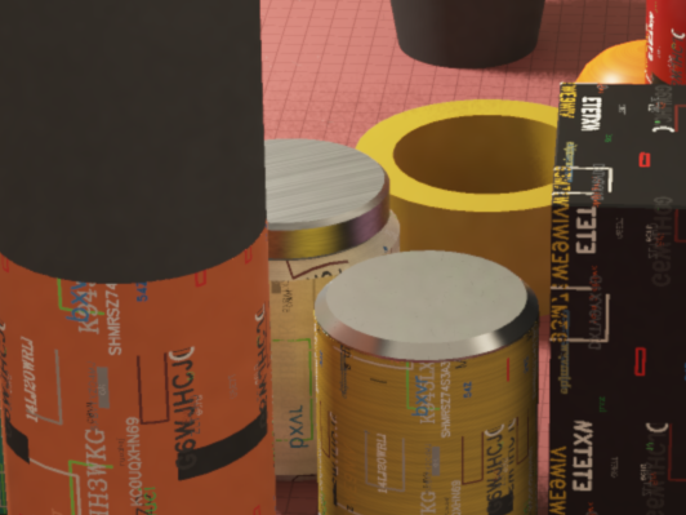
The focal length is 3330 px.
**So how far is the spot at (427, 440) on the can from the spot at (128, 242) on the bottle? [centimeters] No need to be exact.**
As the crow flies, the spot at (427, 440) on the can to the spot at (128, 242) on the bottle is 14 centimetres.

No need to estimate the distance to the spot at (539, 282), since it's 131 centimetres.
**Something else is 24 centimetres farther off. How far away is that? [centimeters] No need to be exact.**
Going by the figure you gave, it's 155 centimetres.

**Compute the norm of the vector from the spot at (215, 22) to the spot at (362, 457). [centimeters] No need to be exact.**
The segment joining the spot at (215, 22) and the spot at (362, 457) has a length of 18 centimetres.

